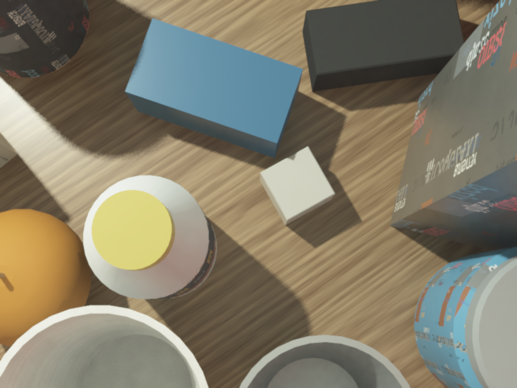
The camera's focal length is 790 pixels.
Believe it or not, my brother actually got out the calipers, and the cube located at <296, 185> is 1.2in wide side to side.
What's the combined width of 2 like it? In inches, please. 2.4
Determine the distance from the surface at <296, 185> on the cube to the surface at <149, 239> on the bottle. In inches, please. 4.8
